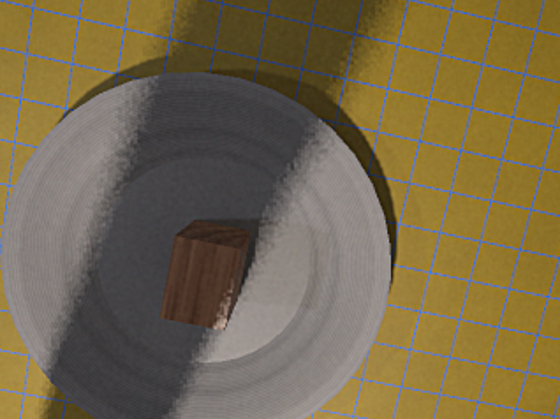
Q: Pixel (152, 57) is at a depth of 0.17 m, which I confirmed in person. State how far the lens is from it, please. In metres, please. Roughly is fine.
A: 0.17
